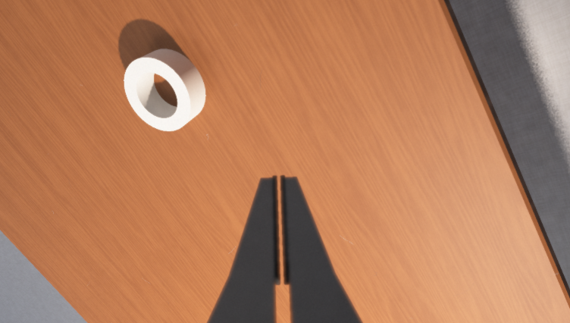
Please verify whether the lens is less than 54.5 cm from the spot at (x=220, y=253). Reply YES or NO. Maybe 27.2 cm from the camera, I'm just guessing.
YES
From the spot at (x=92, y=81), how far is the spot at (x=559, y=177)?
Roughly 88.8 cm
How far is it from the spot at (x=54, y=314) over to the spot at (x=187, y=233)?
Roughly 239.9 cm
